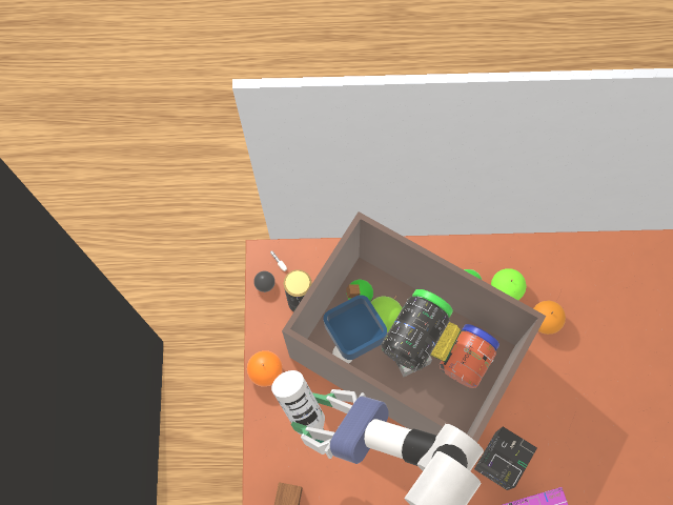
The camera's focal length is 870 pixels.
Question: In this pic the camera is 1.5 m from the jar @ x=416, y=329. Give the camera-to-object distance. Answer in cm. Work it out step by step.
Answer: Distance from the camera = 150.0 cm (given)
No estimate is needed, so the answer is 150.0 cm.
